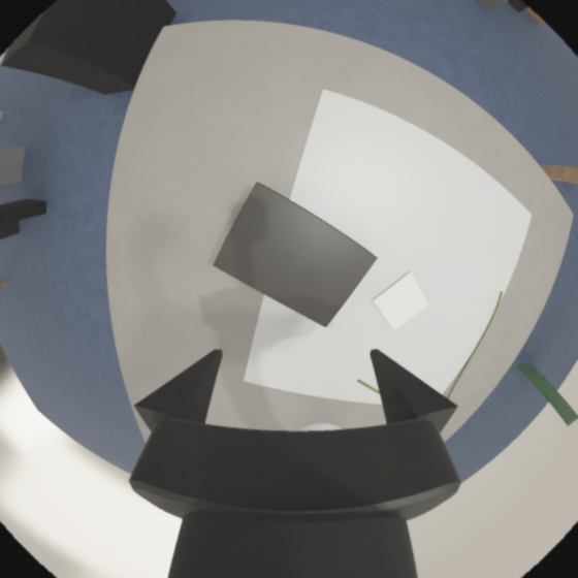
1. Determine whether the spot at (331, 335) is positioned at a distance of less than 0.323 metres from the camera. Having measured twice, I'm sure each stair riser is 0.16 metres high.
yes
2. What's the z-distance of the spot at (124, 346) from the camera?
Roughly 0.291 metres from the viewpoint.
